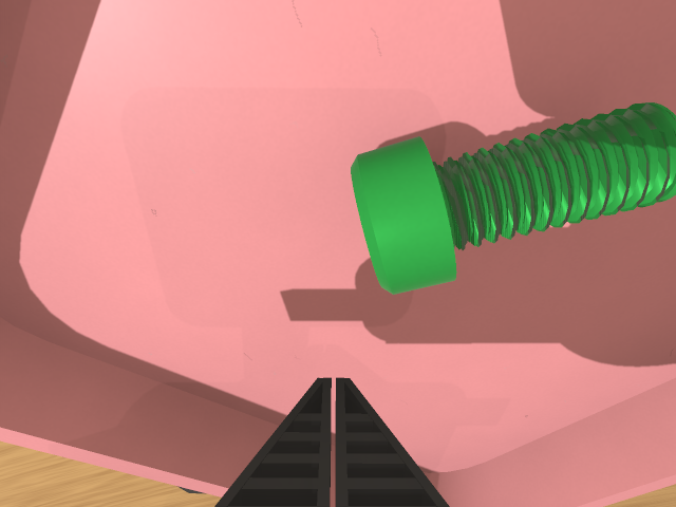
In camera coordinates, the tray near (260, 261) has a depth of 8 cm.
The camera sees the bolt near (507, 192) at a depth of 5 cm.
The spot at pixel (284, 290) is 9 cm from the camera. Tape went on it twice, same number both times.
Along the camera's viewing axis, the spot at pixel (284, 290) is 9 cm out.
